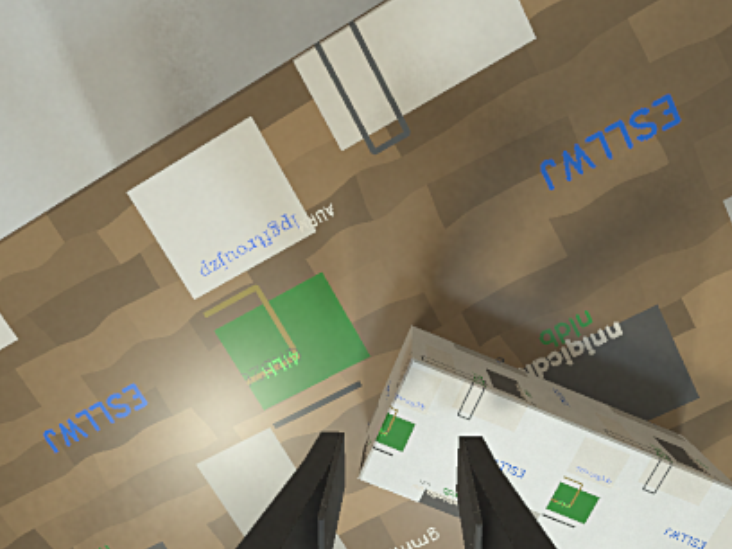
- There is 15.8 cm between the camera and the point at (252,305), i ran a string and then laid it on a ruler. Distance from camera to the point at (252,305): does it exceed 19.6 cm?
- Nope.
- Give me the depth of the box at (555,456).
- 12.7 cm.
